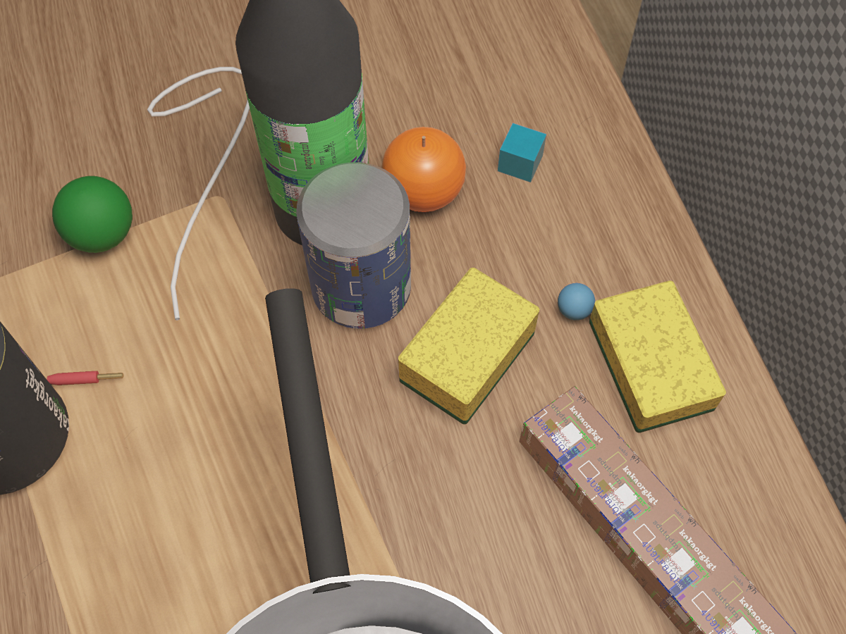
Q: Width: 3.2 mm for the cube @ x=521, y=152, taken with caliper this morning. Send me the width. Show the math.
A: 3.2 mm can't be right, so I'll go by the picture.
Depth ≈ 78.4 cm
Edge pixels: (501, 145), (540, 159)
Apparent size = √((540 − 501)² + (159 − 145)²) = 41 px
Focal length ≈ 1020 px
Real size = depth × apparent size / focal length = 78.4 × 41 / 1020 = 3.2 cm
